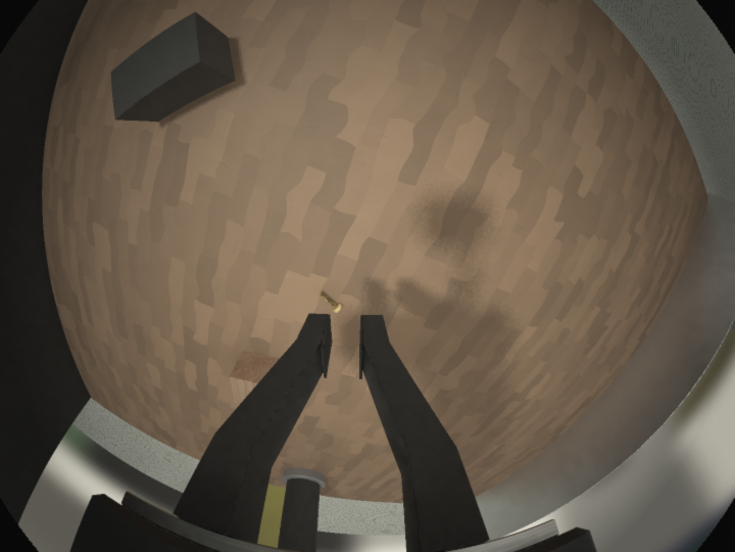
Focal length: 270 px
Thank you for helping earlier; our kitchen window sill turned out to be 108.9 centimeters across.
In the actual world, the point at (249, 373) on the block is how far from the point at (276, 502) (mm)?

2147

